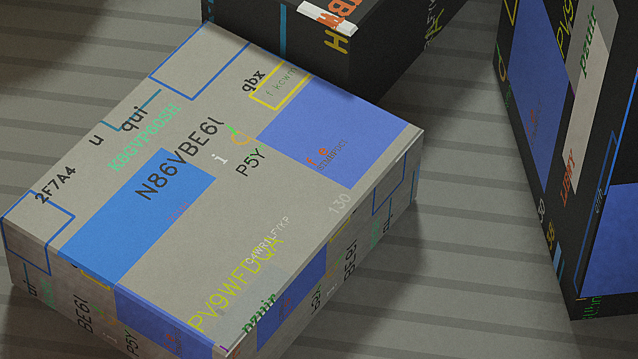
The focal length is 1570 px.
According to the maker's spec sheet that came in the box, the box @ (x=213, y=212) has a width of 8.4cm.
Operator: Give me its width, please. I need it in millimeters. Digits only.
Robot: 84
